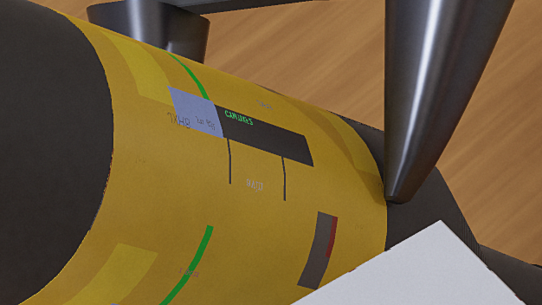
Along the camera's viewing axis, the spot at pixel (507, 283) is 69.6 cm out.
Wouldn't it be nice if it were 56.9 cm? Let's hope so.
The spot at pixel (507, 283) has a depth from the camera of 69.6 cm.
